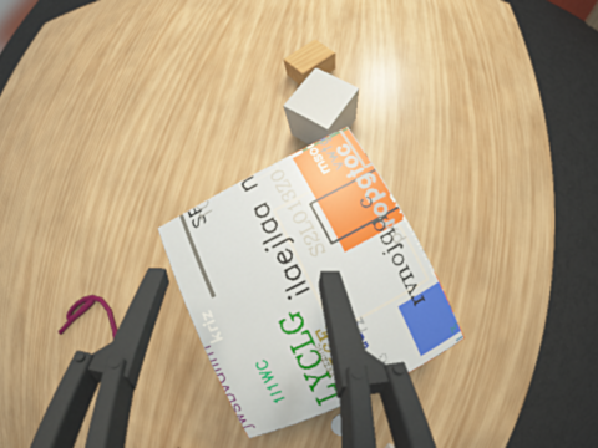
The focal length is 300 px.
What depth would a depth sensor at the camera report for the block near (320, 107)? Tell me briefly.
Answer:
Roughly 0.219 metres from the viewpoint.
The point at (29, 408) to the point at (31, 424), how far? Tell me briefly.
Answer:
0.028 metres
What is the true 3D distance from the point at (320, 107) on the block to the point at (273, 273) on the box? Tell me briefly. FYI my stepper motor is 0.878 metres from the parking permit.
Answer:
Roughly 0.131 metres in a straight line.
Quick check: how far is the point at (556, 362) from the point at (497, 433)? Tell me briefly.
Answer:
About 1.154 metres, straight-line.
